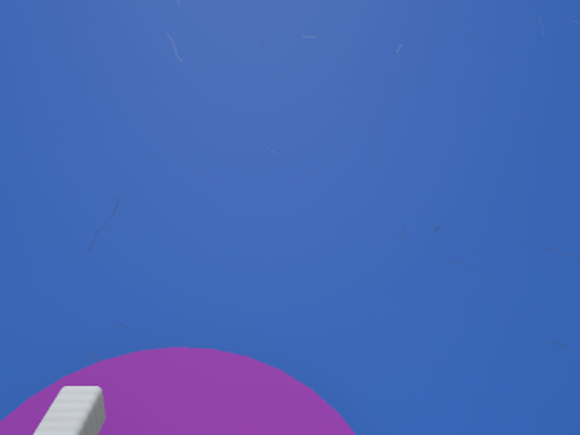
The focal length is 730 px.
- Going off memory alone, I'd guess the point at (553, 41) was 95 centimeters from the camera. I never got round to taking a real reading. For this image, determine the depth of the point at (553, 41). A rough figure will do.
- It's 22 centimeters away.
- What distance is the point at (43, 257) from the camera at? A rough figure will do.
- Maybe 18 centimeters.
